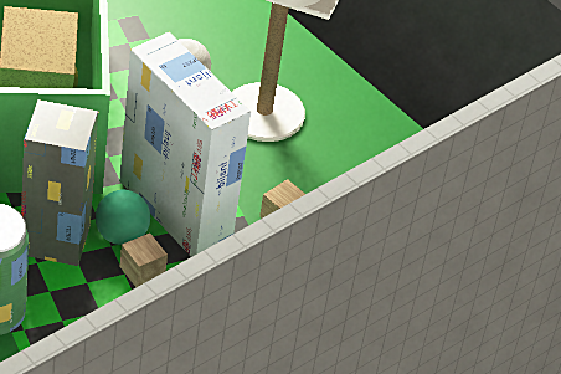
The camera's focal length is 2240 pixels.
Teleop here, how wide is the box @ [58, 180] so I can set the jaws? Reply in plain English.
The box @ [58, 180] has a width of 8 cm.
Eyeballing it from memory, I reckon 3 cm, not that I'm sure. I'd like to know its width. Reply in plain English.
The width of the box @ [58, 180] is 8 cm.
